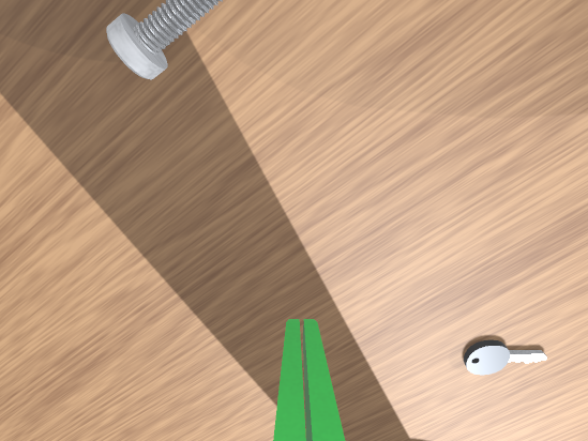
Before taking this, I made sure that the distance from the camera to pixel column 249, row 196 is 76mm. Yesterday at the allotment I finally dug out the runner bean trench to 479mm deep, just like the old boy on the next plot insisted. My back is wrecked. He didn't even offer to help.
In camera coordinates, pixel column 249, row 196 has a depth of 76mm.
